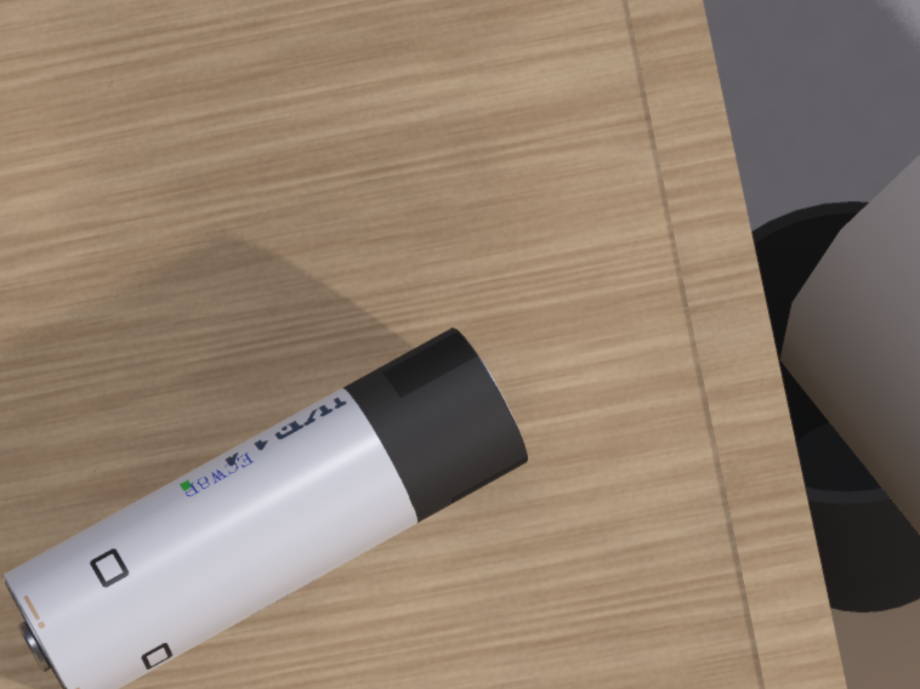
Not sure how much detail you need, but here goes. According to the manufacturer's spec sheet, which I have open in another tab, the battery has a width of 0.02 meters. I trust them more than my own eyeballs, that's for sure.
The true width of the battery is 0.02 meters.
